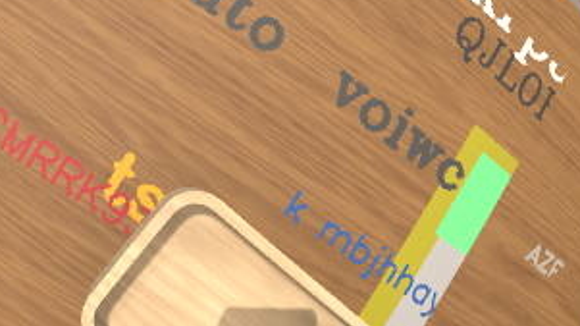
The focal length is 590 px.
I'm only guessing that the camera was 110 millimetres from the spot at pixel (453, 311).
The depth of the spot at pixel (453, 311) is 293 millimetres.
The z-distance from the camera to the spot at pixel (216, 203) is 233 millimetres.
